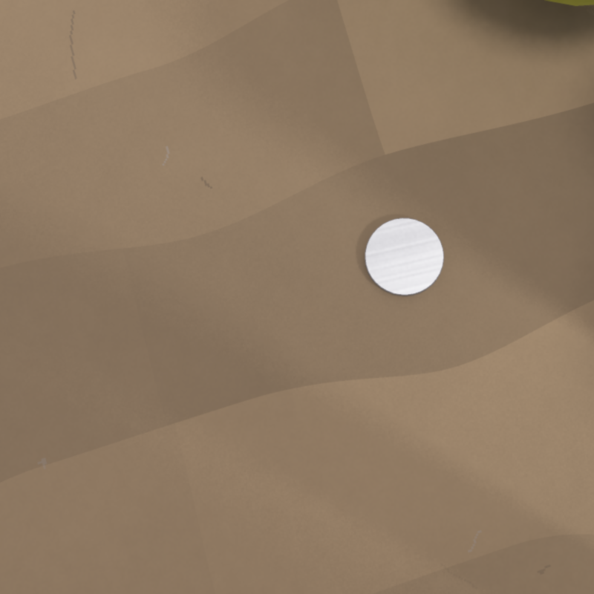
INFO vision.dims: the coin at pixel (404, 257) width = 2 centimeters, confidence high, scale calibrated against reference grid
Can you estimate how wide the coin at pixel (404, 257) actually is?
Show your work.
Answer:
Real span = 2.0 cm (your figure)
So the width is 2.0 cm.
